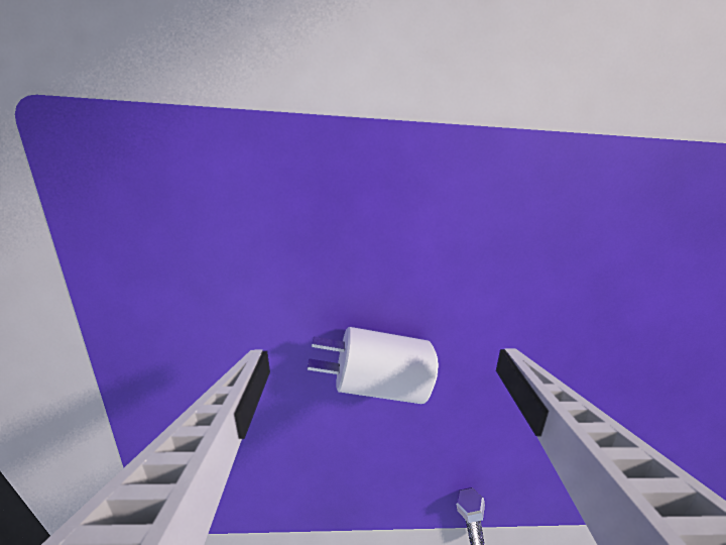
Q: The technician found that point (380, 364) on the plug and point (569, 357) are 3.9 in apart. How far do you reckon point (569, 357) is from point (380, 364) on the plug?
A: 3.9 in
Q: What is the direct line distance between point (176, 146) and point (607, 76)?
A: 6 in
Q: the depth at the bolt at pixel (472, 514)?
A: 6.8 in
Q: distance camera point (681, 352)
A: 6.1 in
